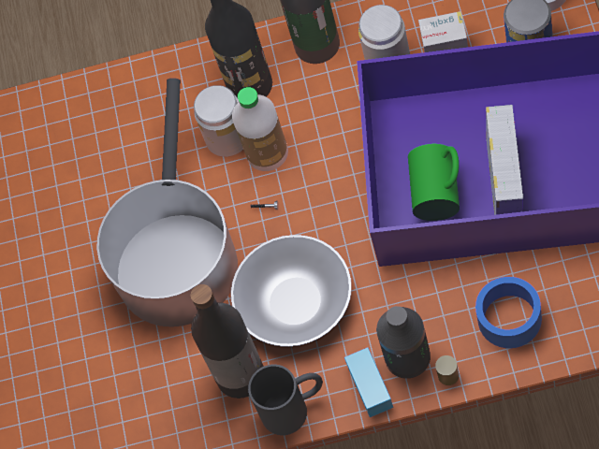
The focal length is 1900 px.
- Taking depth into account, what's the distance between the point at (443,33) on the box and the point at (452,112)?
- 0.13 m
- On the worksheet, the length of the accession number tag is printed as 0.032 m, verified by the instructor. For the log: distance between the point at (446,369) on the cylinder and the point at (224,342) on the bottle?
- 0.34 m
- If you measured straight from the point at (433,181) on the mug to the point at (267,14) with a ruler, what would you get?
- 1.4 m
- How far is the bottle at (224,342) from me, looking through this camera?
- 2.69 m
